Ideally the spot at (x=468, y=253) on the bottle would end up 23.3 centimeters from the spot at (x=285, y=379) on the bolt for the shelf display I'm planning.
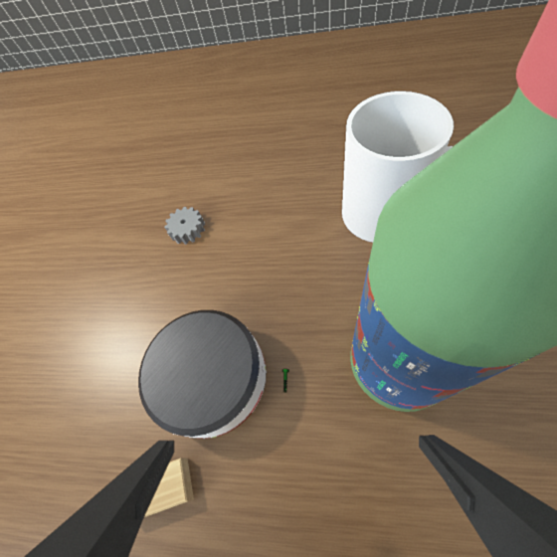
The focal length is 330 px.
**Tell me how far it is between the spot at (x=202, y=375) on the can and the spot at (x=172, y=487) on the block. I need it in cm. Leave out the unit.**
7.1

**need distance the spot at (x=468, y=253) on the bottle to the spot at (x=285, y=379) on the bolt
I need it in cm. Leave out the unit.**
18.3

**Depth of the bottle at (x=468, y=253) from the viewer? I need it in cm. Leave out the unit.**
8.2

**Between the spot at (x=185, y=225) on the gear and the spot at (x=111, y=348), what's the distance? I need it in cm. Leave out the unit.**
12.5

